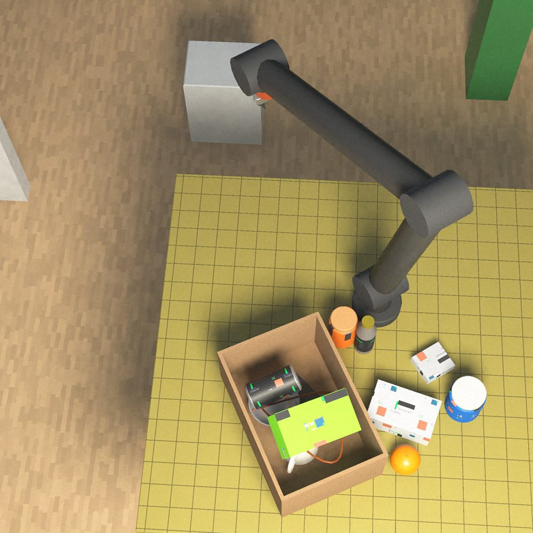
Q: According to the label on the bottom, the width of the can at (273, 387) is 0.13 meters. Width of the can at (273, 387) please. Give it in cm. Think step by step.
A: Physical span ≈ 13.0 cm (given)
There's nothing to calculate: the width is 13.0 cm.
